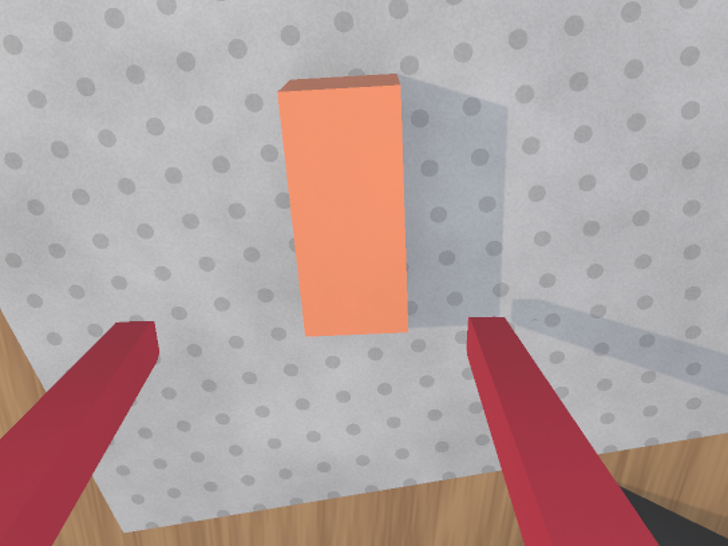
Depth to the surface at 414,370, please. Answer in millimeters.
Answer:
191 millimetres.
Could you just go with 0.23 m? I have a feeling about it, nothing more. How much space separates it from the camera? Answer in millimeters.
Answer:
191 millimetres.
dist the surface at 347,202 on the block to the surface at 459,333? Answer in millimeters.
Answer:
66 millimetres.
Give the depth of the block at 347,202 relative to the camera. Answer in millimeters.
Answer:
142 millimetres.
